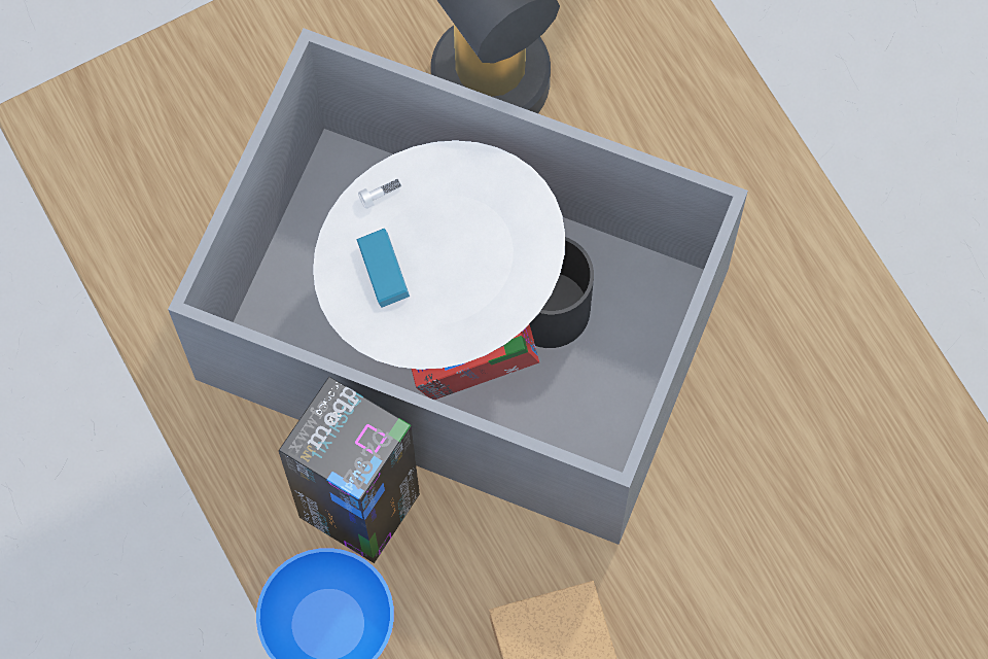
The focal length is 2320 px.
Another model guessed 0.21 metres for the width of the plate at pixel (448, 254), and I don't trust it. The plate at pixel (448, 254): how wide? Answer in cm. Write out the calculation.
Distance ≈ 183.4 cm
Opposite edges: (319, 299), (559, 209)
Size in the image = √((559 − 319)² + (299 − 209)²) = 256 px
Physical size = distance × size in the image ÷ focal length = 183.4 × 256 ÷ 2320 = 20.2 cm
